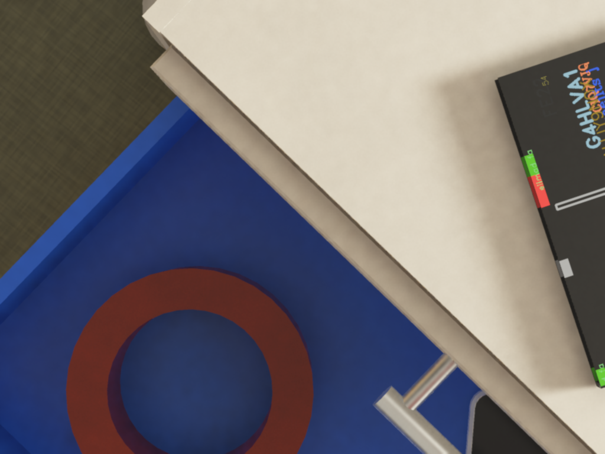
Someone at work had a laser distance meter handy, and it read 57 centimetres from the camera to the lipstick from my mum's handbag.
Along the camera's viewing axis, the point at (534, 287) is 54 centimetres out.
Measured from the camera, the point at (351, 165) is 54 centimetres away.
